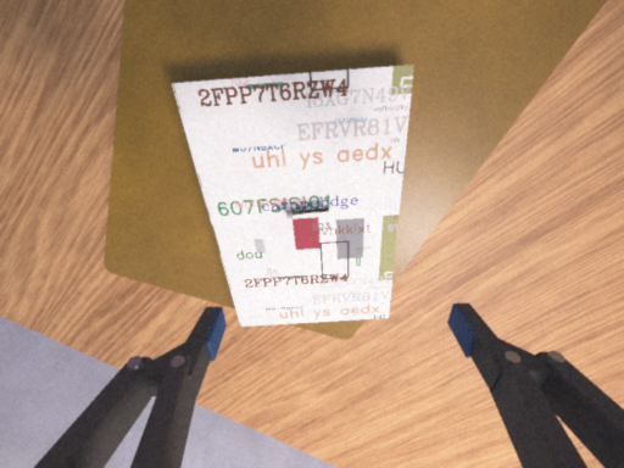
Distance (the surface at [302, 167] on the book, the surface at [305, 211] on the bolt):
1.2 inches.
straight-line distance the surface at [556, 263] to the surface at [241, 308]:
11.3 inches.
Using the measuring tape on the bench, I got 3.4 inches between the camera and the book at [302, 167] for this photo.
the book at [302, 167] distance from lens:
3.4 inches.
